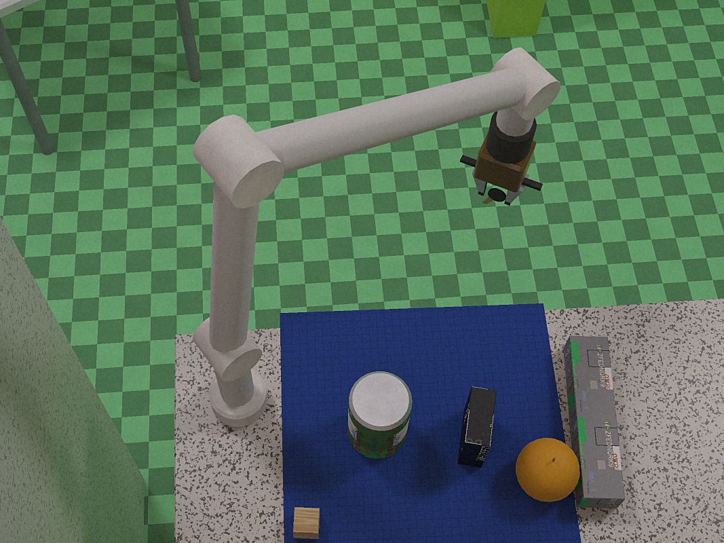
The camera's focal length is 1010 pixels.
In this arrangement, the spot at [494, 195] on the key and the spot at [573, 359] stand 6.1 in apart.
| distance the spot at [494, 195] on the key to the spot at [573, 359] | 6.1 in |
